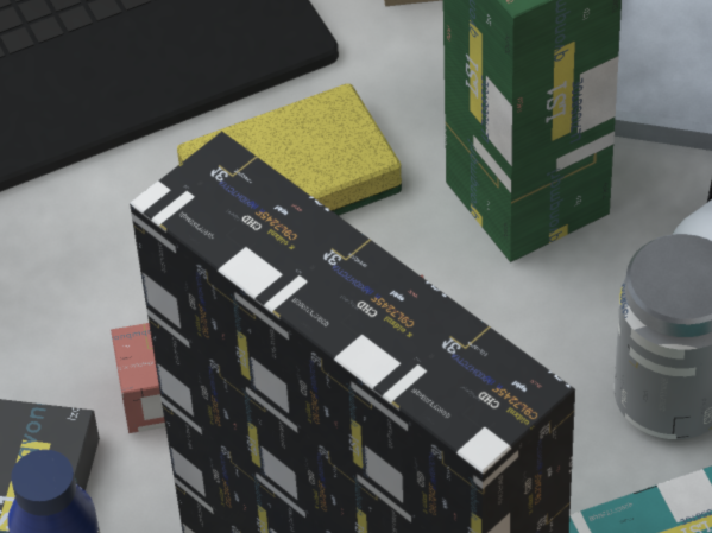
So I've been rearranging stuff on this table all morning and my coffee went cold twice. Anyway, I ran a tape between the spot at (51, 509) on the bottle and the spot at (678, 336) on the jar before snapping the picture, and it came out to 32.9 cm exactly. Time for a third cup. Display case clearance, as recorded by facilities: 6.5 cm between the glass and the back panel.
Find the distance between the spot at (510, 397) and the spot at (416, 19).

about 58.4 cm

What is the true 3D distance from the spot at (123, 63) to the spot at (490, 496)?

about 59.5 cm

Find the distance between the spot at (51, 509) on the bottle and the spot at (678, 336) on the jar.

32.9 cm

